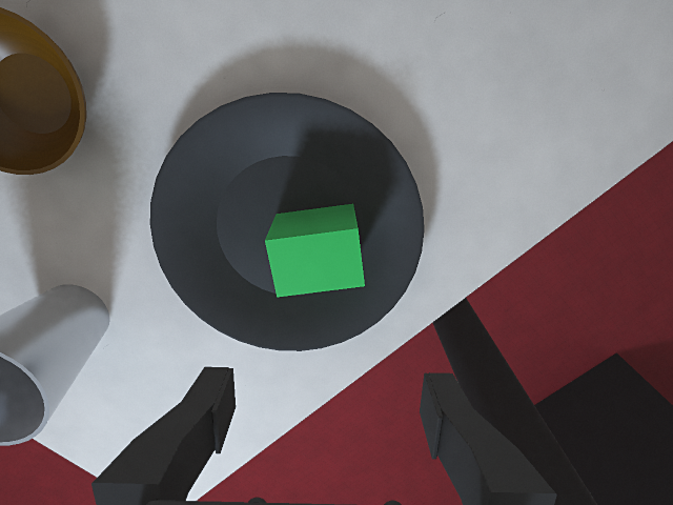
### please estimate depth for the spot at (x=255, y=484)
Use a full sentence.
The z-distance from the camera to the spot at (x=255, y=484) is 1.435m.

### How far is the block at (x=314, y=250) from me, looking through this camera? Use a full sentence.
The depth of the block at (x=314, y=250) is 0.263m.

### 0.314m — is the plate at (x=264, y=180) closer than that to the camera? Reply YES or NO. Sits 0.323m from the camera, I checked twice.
NO

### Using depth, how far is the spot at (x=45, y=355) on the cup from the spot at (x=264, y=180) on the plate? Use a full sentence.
Between the spot at (x=45, y=355) on the cup and the spot at (x=264, y=180) on the plate, the distance is 0.198m.

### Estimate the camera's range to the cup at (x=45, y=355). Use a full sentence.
The distance between the lens and the cup at (x=45, y=355) is 0.282m.

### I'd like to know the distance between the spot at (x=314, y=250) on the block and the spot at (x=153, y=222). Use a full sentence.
The direct distance between the spot at (x=314, y=250) on the block and the spot at (x=153, y=222) works out to 0.134m.

